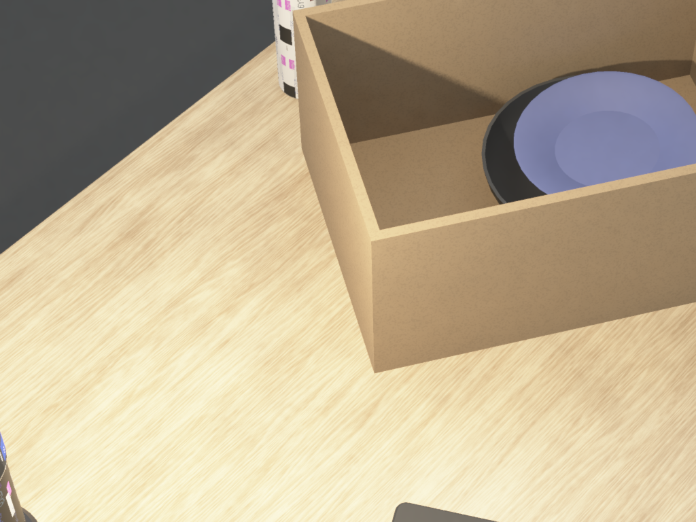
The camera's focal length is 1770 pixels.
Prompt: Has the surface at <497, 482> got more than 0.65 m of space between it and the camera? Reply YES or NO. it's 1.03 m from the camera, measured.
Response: YES

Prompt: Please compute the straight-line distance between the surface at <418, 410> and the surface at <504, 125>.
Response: 0.22 m

